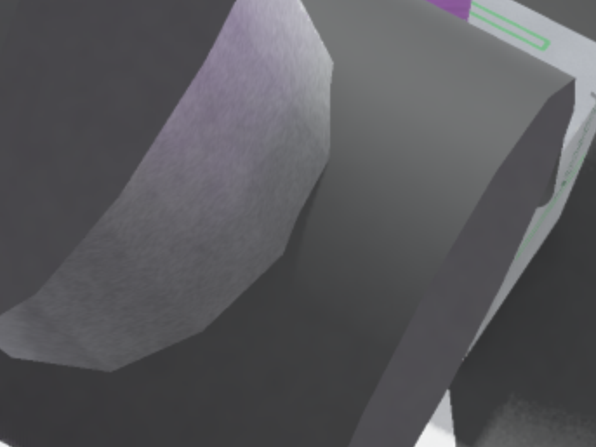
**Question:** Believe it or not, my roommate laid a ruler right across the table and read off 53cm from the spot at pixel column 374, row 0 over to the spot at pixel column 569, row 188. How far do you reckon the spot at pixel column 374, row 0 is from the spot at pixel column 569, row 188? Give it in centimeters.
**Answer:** 53 centimetres

